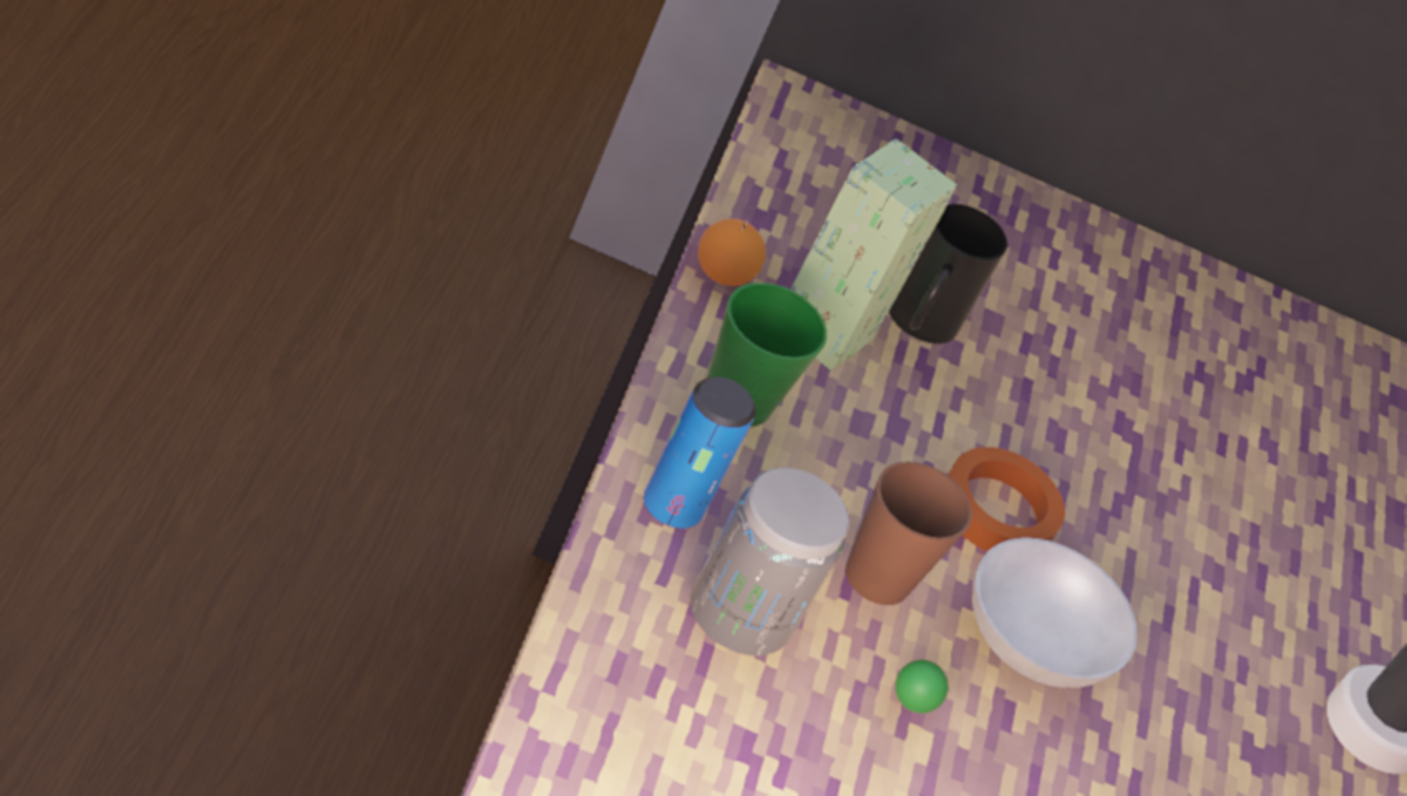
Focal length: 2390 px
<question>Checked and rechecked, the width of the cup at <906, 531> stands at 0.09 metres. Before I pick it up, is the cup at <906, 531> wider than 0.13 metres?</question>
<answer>no</answer>
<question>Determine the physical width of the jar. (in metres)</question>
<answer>0.11 metres</answer>
